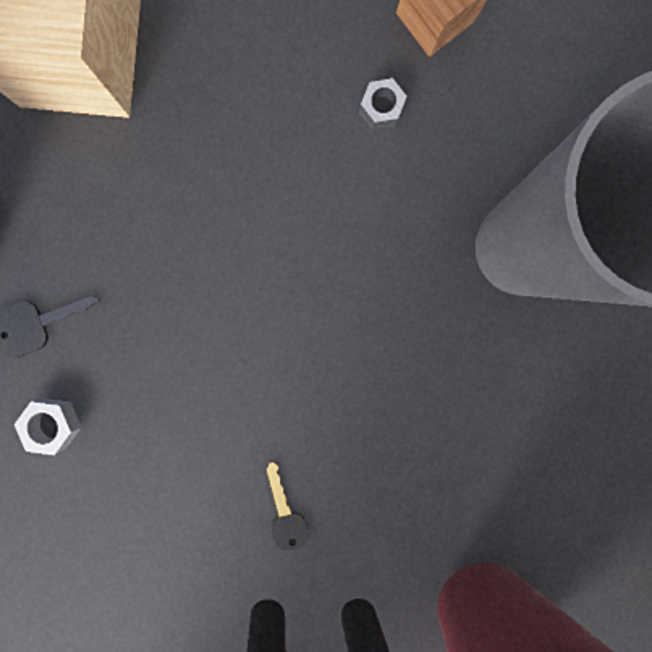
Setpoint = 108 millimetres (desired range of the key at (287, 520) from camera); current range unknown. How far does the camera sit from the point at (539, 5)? 273 millimetres
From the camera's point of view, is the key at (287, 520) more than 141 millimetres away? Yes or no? yes
